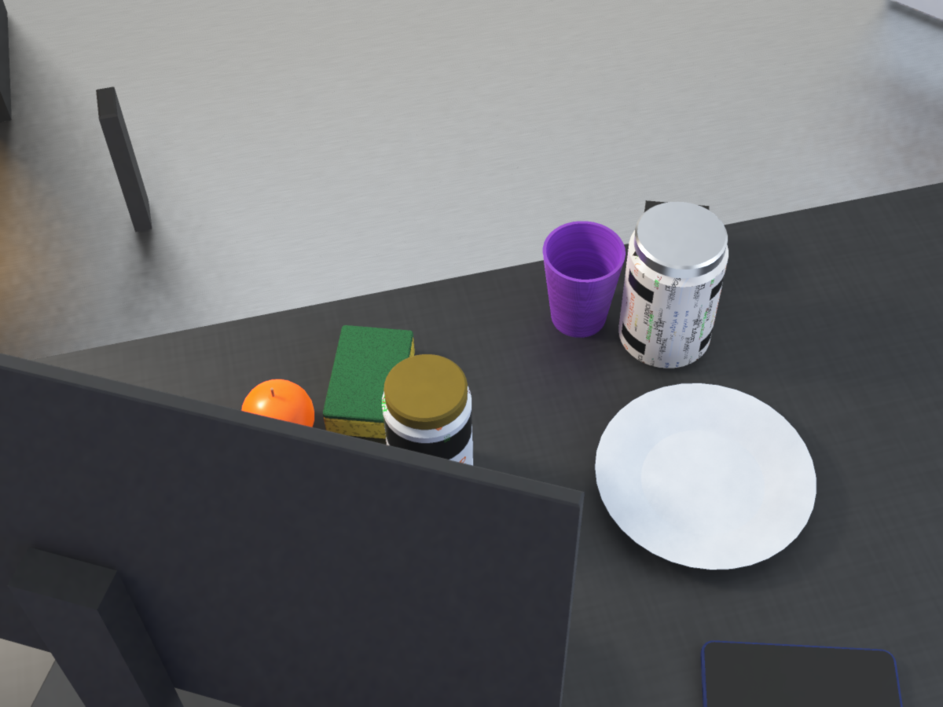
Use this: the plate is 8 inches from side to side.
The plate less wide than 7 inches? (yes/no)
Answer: no
